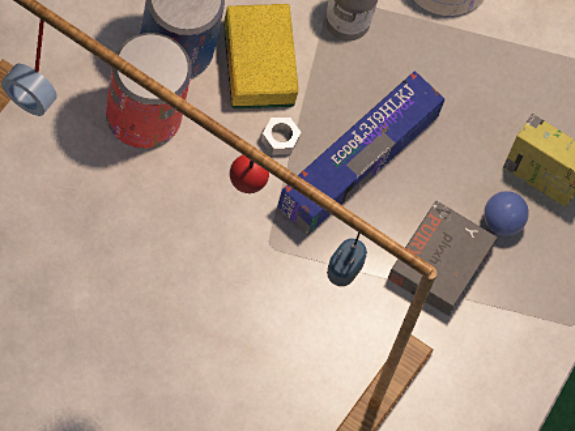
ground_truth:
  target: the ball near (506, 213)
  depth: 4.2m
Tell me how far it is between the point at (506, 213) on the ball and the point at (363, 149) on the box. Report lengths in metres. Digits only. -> 0.2
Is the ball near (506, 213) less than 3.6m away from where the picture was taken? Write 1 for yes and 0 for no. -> 0
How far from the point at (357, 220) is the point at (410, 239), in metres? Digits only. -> 0.49
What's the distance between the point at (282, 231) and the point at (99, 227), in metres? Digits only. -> 0.24
